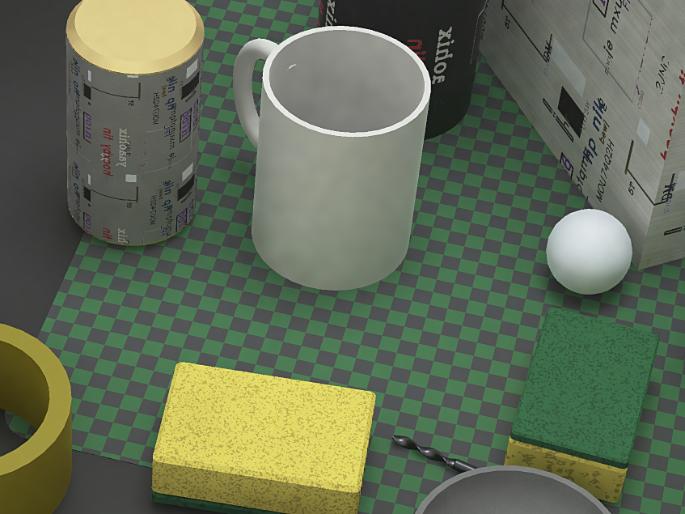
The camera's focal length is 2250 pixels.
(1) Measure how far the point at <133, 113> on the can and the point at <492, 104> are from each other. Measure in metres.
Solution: 0.248
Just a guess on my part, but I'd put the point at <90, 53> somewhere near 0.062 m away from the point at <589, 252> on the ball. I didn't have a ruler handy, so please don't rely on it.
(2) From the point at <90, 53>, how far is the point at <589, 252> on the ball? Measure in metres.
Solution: 0.263
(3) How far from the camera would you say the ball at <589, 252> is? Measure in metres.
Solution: 1.109
